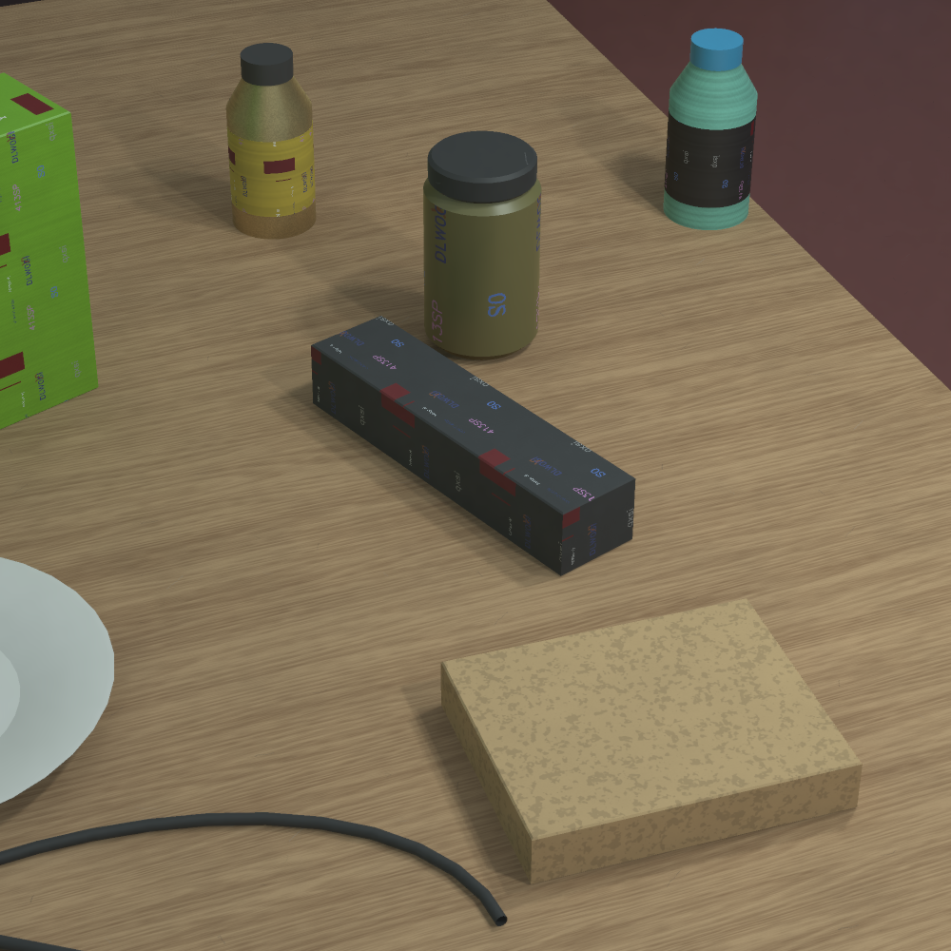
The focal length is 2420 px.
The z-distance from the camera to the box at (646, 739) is 1021 millimetres.
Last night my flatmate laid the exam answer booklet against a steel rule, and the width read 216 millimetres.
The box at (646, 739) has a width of 150 millimetres.
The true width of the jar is 62 millimetres.
